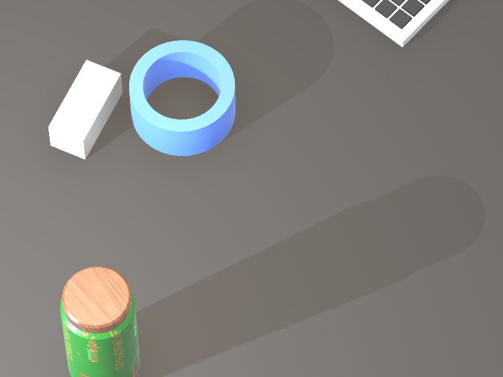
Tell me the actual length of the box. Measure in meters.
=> about 0.09 m
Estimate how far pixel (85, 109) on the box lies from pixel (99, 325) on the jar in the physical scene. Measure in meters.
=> about 0.3 m
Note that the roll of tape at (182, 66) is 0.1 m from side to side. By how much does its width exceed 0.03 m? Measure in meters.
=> 0.07 m
